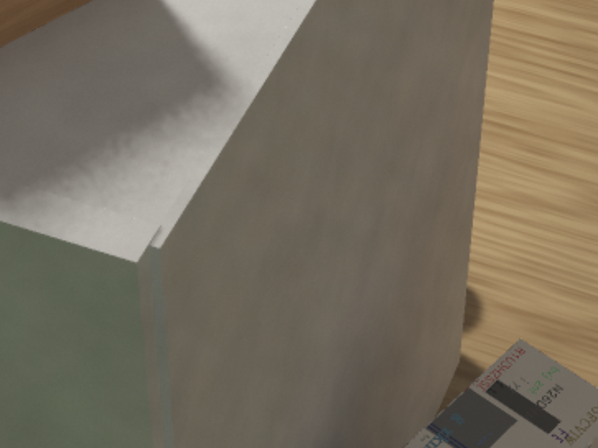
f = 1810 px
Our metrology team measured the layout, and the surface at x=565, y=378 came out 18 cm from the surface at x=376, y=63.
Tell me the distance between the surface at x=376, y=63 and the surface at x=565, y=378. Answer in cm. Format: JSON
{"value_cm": 18}
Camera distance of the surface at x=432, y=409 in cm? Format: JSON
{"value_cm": 100.5}
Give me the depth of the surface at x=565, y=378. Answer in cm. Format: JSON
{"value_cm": 77.7}
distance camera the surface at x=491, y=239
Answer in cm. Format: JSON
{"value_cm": 111.7}
